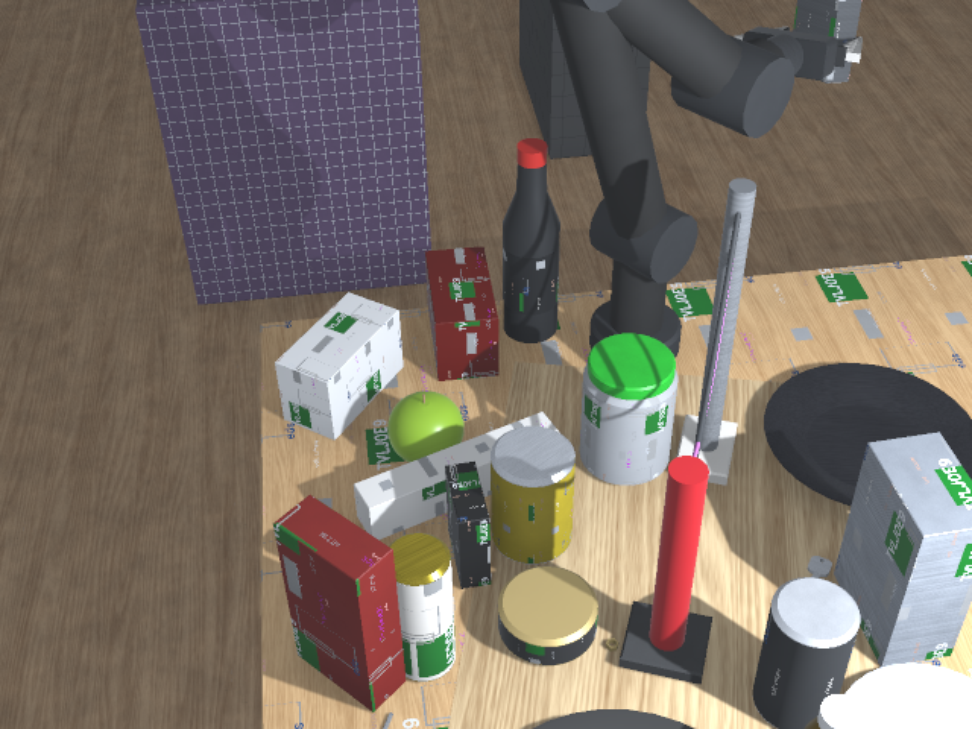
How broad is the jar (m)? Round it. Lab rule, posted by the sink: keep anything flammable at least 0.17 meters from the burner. 0.09 meters
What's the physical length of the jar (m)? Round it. 0.14 meters
